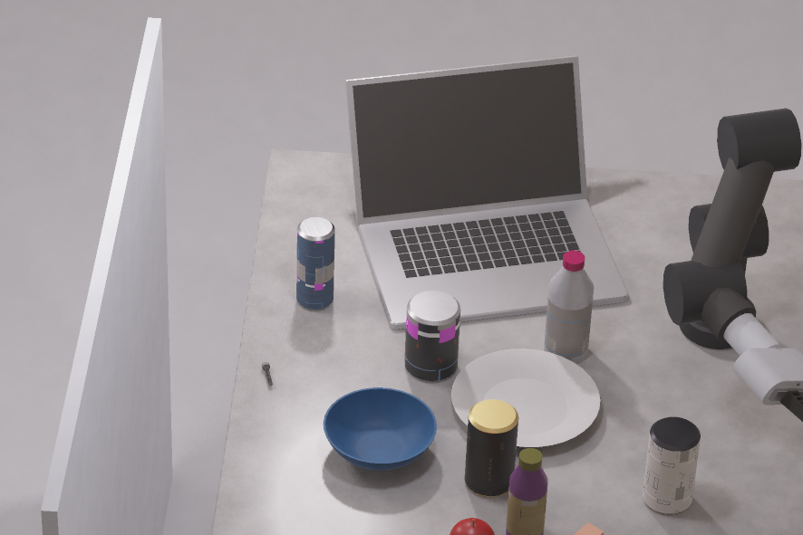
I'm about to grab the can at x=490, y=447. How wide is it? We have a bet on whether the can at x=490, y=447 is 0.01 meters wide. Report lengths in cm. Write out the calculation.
Distance ≈ 395.6 cm
Endpoints: (467, 446), (516, 449)
Span in pixels = √((516 - 467)² + (449 - 446)²) = 49 px
Focal length ≈ 3010 px
Actual span = distance · span in pixels / focal length = 395.6 · 49 / 3010 = 6.4 cm
